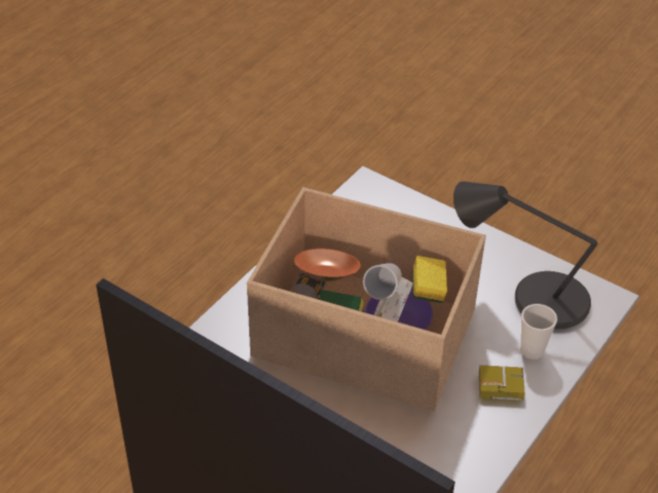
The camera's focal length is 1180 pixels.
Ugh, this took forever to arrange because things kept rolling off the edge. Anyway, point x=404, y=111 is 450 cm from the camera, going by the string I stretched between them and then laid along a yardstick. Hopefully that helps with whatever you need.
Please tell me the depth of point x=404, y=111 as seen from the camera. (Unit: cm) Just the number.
450
